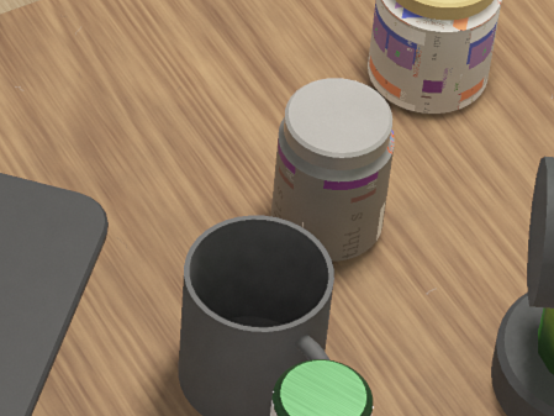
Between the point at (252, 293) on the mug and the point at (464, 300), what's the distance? 13 cm
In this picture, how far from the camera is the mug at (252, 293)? 160 cm
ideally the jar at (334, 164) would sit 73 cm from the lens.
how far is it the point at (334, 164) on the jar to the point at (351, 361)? 12 cm
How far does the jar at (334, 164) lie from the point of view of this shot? 158 cm
